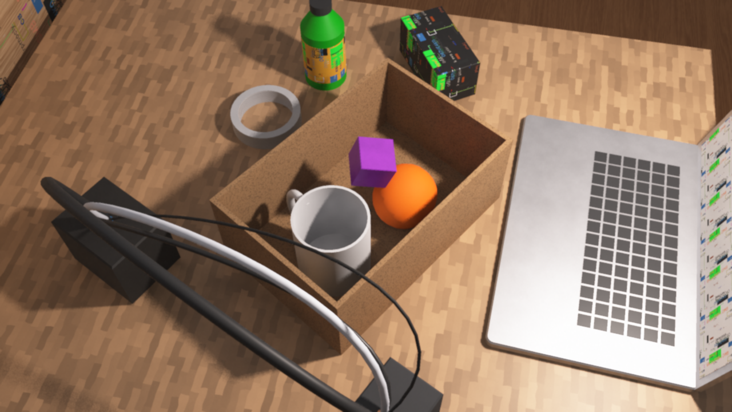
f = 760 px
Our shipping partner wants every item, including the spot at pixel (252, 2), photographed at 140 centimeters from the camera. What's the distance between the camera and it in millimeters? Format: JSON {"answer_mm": 1208}
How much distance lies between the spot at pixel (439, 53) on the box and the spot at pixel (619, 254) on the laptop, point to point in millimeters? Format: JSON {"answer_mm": 363}
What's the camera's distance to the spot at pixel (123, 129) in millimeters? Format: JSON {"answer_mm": 1065}
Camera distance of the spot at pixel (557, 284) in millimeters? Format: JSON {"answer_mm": 910}
